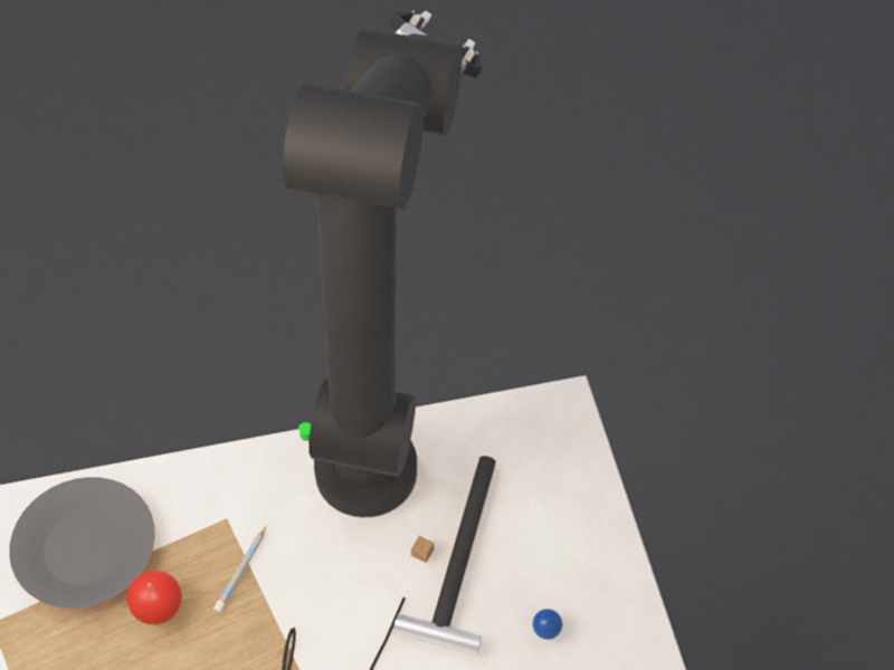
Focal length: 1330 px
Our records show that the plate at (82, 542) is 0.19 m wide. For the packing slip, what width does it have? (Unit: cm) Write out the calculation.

Actual size: about 19.0 cm (given)
No estimate is needed, so the answer is 19.0 cm.
